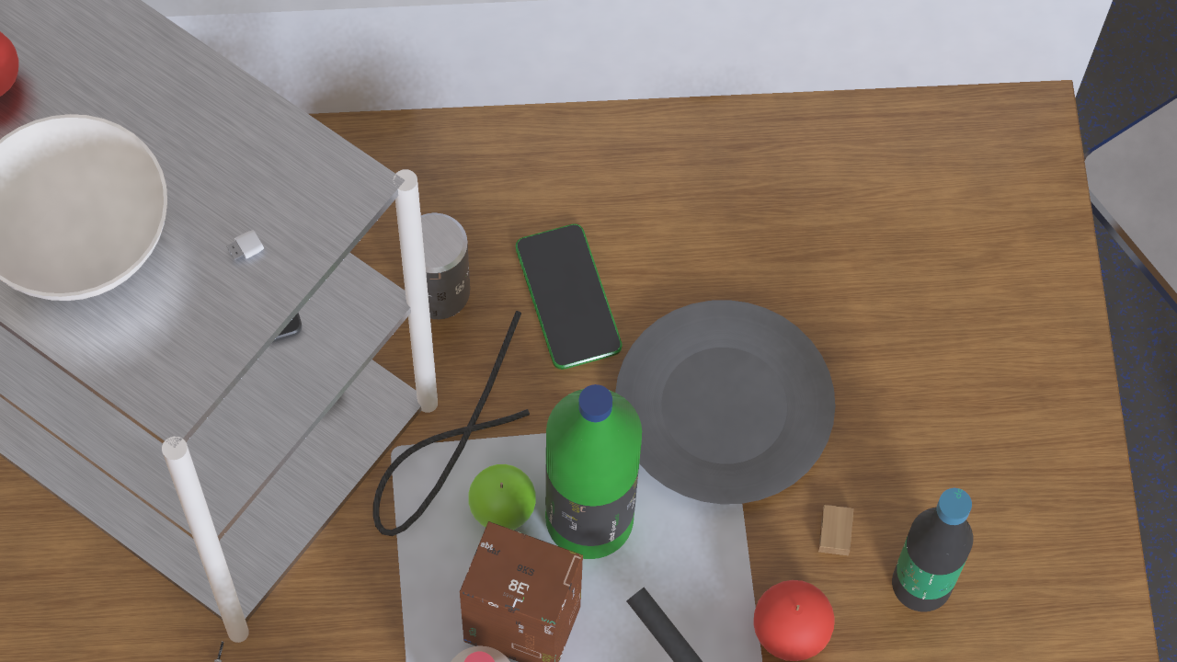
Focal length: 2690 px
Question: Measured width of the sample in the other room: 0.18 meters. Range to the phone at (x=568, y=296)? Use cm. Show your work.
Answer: Real span ≈ 7.3 cm
Edge pixels: (534, 307), (601, 285)
Apparent span = √((601 − 534)² + (307 − 285)²) = 71 px
Distance from the camera = focal length × real span / apparent span = 2690 × 7.3 / 71 = 276.6 cm
